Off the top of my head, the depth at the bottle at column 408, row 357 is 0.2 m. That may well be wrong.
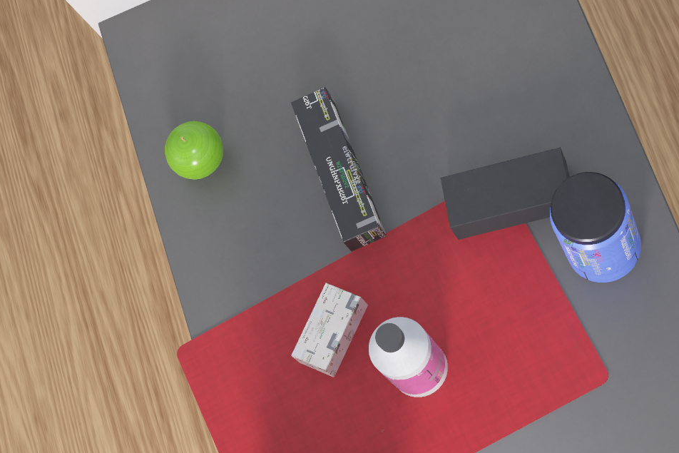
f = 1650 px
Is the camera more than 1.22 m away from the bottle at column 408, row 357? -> yes
